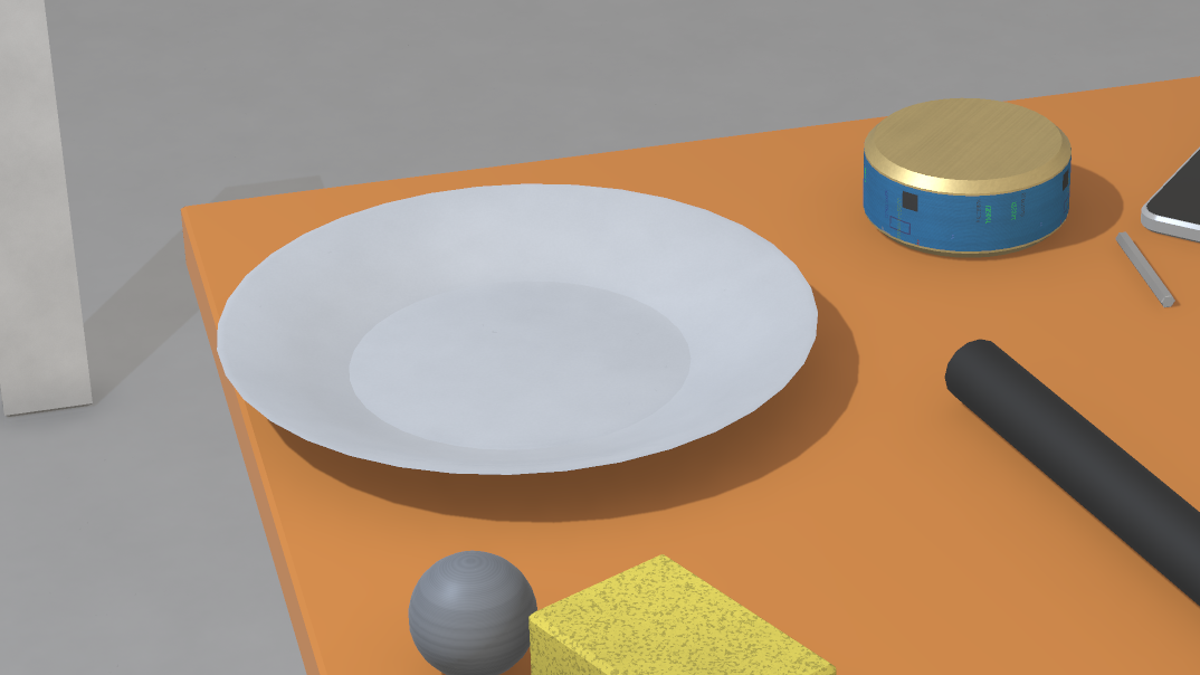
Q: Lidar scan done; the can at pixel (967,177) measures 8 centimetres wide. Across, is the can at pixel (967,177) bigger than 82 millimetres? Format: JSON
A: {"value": false}
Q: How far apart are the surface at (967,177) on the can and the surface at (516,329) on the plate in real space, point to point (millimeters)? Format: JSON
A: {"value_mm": 185}
